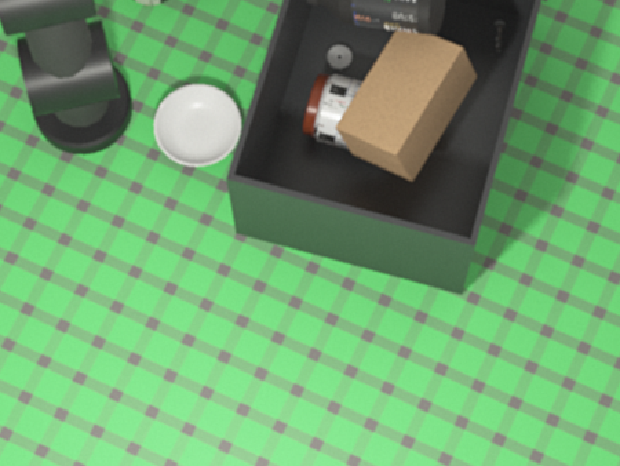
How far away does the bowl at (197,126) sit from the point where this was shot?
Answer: The scene depth at the bowl at (197,126) is 7.5 feet.
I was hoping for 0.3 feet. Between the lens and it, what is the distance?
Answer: Relative to the camera, the bowl at (197,126) sits at a depth of 7.5 feet.
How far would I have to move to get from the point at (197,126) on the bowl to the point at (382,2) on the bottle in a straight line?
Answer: The point at (197,126) on the bowl and the point at (382,2) on the bottle are 1.1 feet apart.
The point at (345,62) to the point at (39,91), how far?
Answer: Going straight from the point at (345,62) to the point at (39,91) covers 1.4 feet.
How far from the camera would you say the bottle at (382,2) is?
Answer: The range from the camera to the bottle at (382,2) is 6.9 feet.
